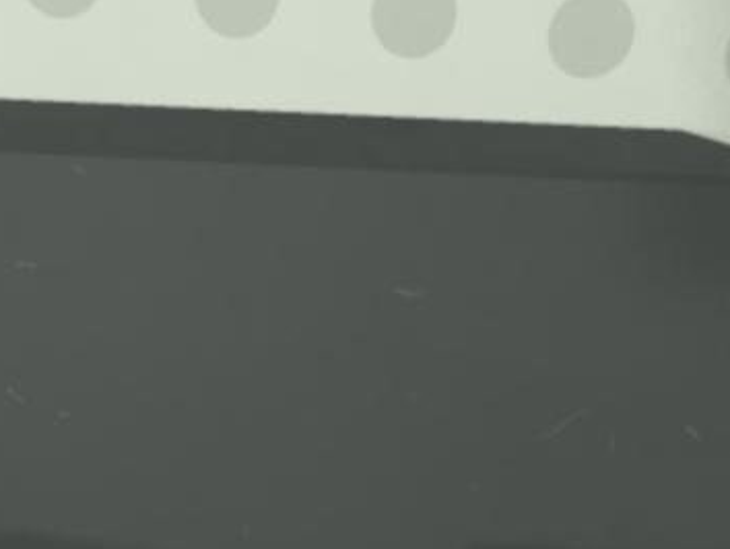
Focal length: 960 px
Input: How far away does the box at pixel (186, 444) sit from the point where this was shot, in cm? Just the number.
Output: 9.2
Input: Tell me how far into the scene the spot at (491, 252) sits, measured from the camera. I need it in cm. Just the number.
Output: 8.9
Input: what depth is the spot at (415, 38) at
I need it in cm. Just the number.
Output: 12.7
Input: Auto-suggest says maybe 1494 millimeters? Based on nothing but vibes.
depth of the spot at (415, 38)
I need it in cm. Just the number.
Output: 12.7
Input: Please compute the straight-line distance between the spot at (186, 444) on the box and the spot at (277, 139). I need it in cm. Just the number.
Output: 3.2
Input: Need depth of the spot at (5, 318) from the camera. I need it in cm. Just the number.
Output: 8.8
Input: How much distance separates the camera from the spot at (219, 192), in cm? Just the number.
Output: 8.6
